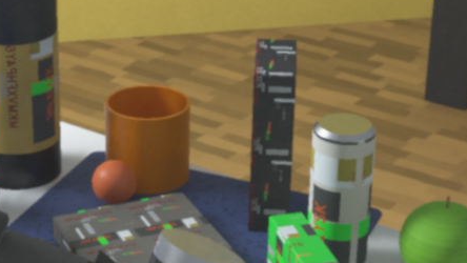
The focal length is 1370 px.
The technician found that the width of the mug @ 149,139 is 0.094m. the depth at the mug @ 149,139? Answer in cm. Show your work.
Actual size ≈ 9.4 cm, as given
Edge pixels: (105, 139), (188, 139)
Size in the image = 188 − 105 = 83 px
Depth = focal length × actual size ÷ size in the image = 1370 × 9.4 ÷ 83 = 155.2 cm
